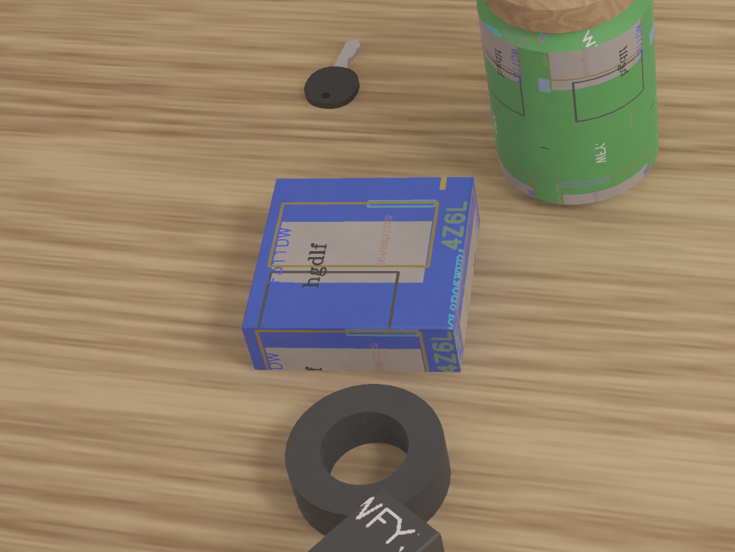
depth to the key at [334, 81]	785 mm
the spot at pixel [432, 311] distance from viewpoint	656 mm
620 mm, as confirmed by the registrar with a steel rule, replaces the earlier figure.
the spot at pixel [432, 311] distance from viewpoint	620 mm
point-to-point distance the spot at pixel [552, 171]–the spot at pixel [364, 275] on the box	84 mm
